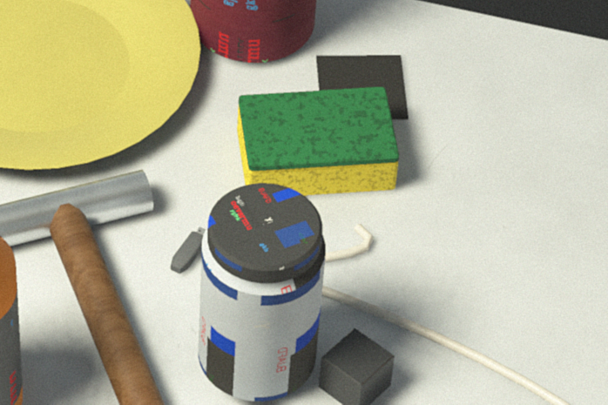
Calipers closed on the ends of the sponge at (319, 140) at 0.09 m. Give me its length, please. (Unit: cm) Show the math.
Real span ≈ 9.0 cm (your figure)
So the length is 9.0 cm.
